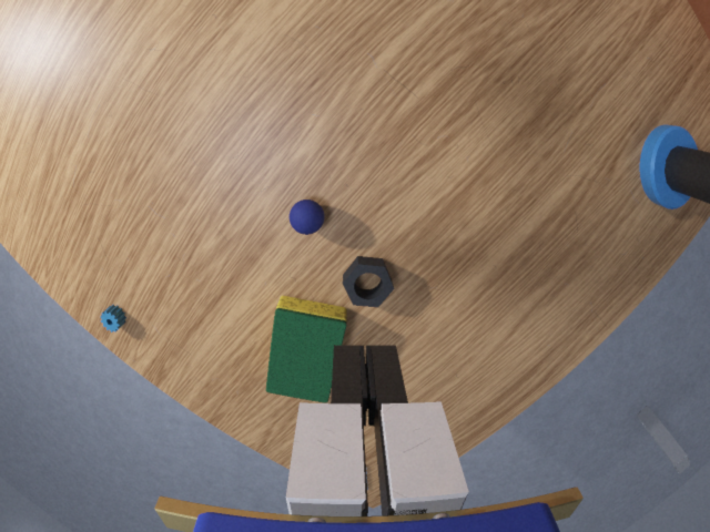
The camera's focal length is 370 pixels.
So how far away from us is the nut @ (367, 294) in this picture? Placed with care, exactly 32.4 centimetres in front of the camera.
32.4 centimetres
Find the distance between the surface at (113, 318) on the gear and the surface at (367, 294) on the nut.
26.5 centimetres
